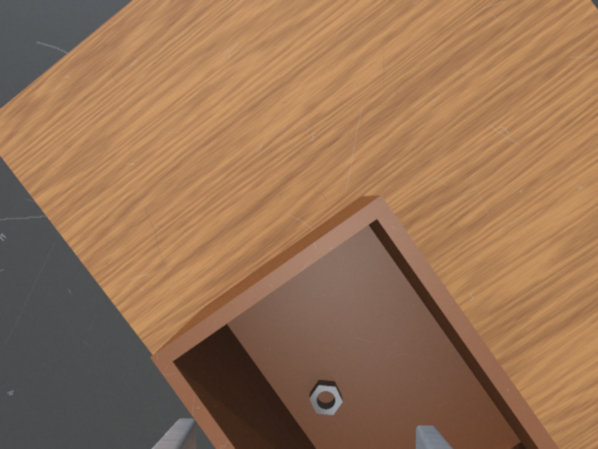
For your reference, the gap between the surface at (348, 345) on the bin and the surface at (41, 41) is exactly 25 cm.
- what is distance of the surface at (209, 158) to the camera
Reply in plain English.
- The z-distance from the camera to the surface at (209, 158) is 26.8 cm.
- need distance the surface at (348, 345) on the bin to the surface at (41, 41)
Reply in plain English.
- In the real scene, the surface at (348, 345) on the bin and the surface at (41, 41) are separated by 25 cm, point to point.
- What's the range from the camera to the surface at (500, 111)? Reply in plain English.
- The surface at (500, 111) sits 25.9 cm from the camera.
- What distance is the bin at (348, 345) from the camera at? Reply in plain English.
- Seen from the camera, the bin at (348, 345) lies at a depth of 26.6 cm.
